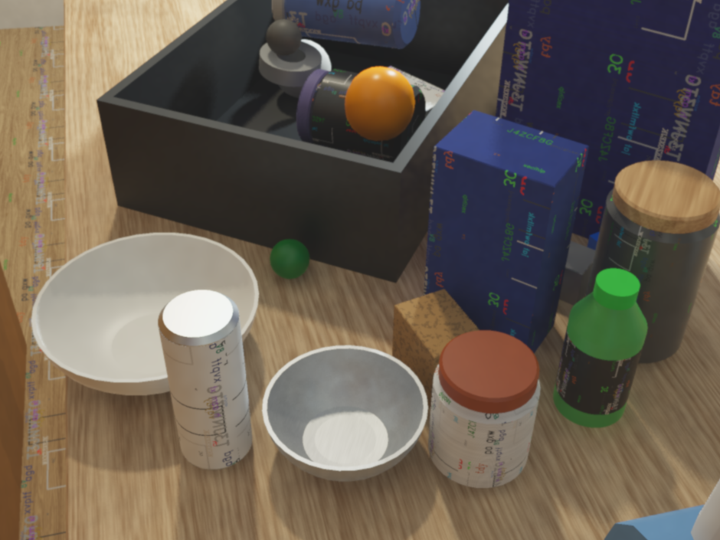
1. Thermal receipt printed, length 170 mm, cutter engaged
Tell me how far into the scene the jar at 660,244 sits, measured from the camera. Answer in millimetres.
664
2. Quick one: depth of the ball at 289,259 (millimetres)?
804
